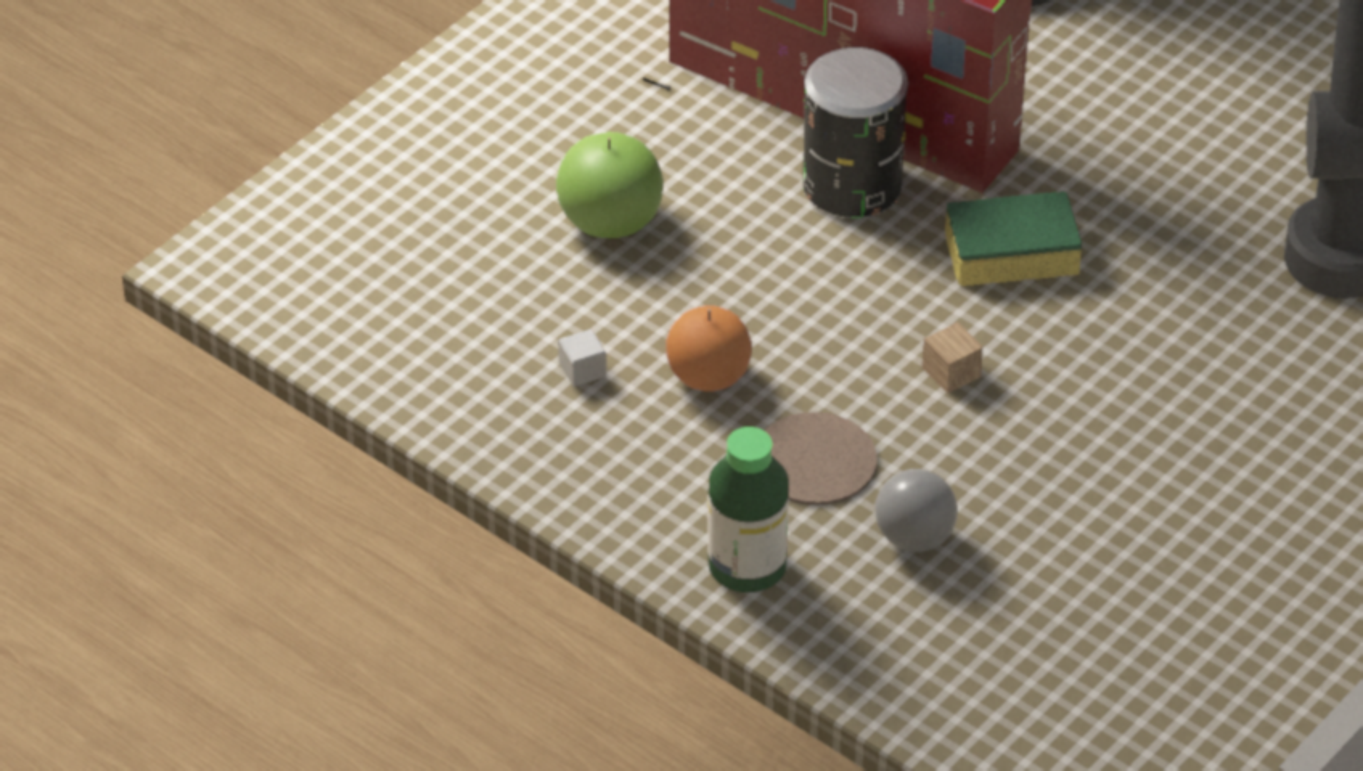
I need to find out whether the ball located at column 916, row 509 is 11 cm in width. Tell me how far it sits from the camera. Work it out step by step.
Actual size ≈ 5.4 cm
Edge pixels: (887, 481), (944, 538)
Size in pixels = √((944 − 887)² + (538 − 481)²) = 81 px
Focal length ≈ 4340 px
Depth = focal length × actual size ÷ size in pixels = 4340 × 5.4 ÷ 81 = 289.3 cm
